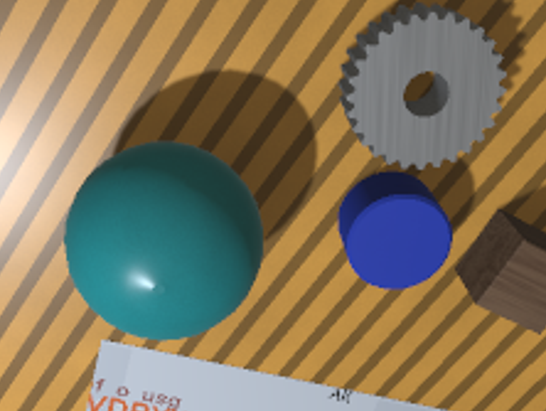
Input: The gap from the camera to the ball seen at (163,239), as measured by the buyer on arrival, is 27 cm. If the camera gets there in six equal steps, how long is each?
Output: 4.5 cm.
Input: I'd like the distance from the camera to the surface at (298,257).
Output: 36.2 cm.
